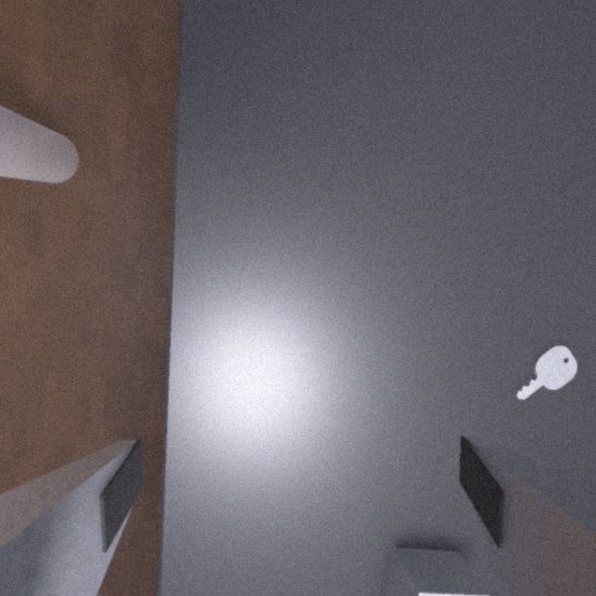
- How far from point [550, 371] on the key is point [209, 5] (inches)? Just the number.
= 12
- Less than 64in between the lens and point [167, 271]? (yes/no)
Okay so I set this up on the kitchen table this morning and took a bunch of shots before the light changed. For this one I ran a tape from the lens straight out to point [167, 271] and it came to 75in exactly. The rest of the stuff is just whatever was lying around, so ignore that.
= no
